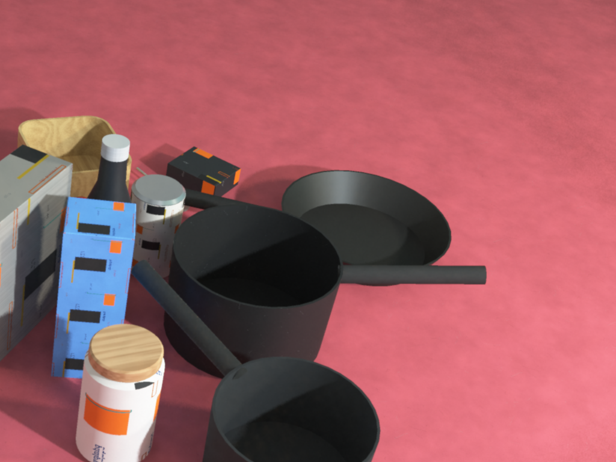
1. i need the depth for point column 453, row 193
~167 cm.
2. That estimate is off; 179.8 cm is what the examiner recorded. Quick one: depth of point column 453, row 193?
179.8 cm.
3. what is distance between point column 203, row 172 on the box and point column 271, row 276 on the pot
~24.7 cm.
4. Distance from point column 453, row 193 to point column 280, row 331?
~61.8 cm.
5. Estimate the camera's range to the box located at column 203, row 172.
~163.7 cm.
